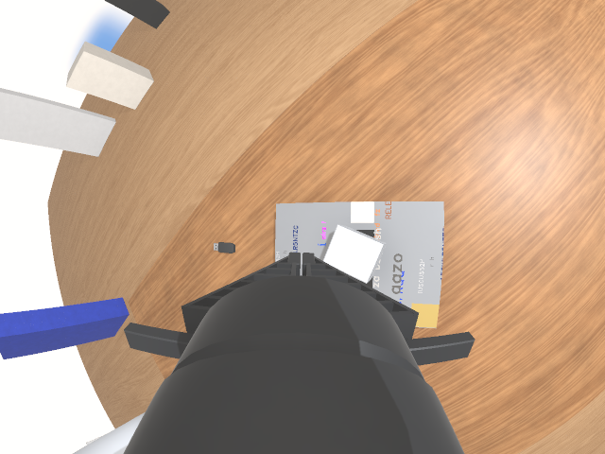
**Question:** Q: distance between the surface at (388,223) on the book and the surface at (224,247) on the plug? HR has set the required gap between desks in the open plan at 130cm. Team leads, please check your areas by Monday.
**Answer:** The distance is about 26.8cm.

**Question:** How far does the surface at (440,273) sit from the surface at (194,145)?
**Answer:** About 164.1cm apart.

